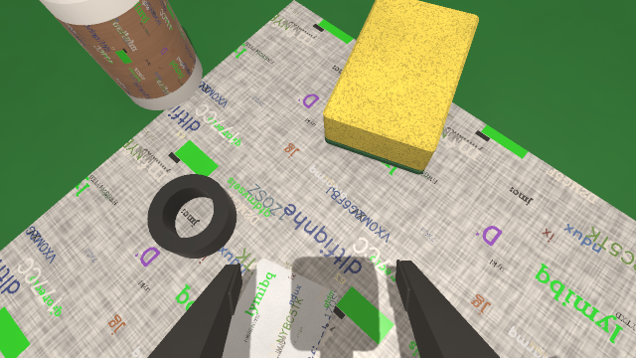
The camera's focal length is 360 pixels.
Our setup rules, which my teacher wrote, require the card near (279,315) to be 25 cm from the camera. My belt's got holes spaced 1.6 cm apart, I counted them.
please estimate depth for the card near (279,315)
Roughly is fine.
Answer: Roughly 22 cm.
